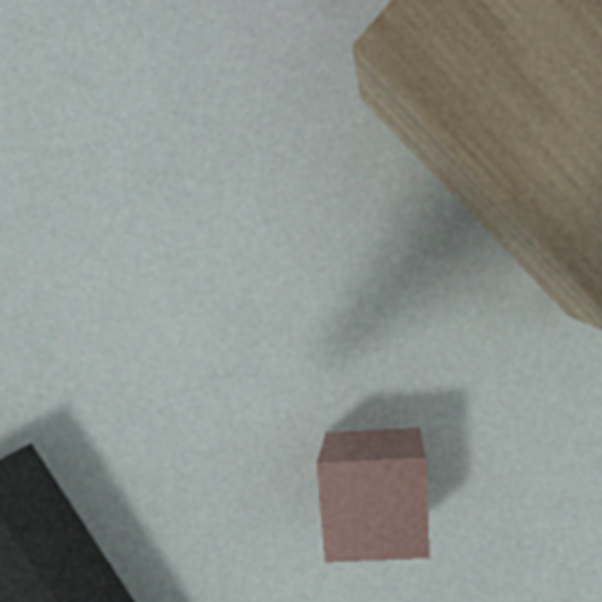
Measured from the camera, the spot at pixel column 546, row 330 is 19.5 cm away.
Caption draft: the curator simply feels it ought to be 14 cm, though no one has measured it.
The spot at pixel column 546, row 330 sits 19.5 cm from the camera.
